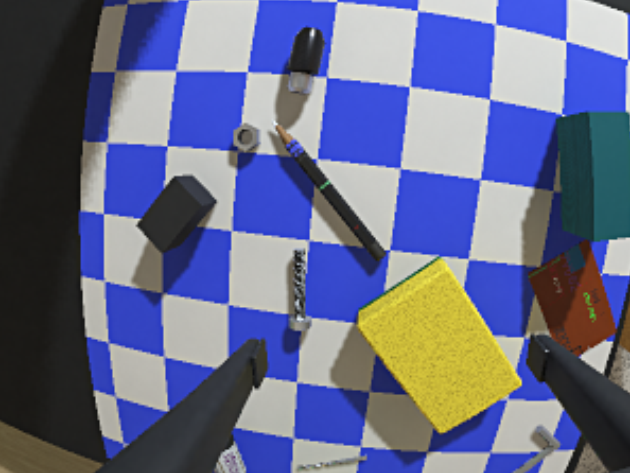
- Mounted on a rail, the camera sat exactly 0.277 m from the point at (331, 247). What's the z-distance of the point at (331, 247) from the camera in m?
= 0.277
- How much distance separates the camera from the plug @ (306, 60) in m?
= 0.239
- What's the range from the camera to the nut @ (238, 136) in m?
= 0.266
